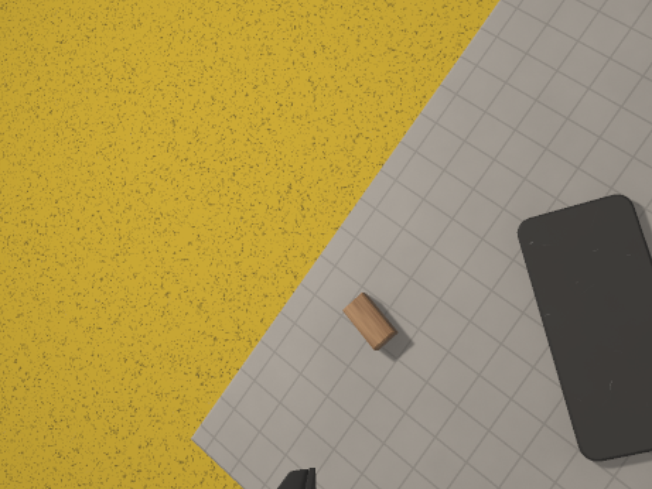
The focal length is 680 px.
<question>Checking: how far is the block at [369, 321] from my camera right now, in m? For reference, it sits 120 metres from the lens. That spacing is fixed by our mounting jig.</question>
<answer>Roughly 0.454 metres. The 120 metres figure must have the wrong number or unit.</answer>
